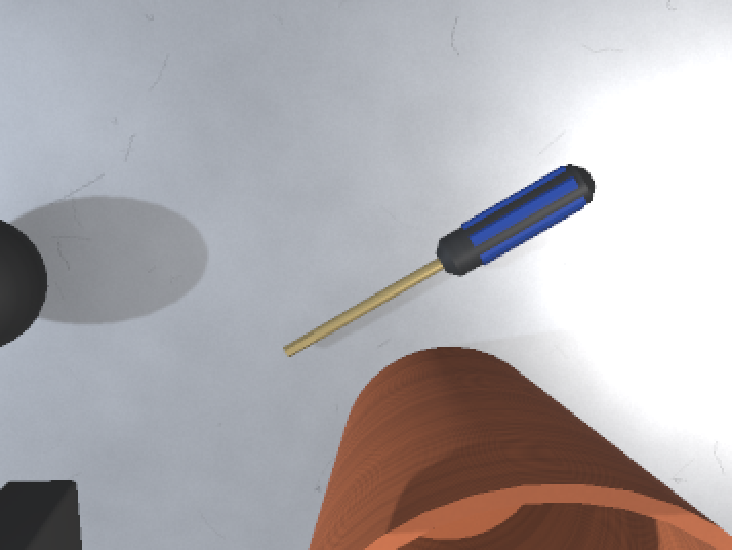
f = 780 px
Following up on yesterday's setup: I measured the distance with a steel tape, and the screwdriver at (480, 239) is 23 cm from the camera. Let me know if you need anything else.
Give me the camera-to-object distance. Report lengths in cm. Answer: 23 cm
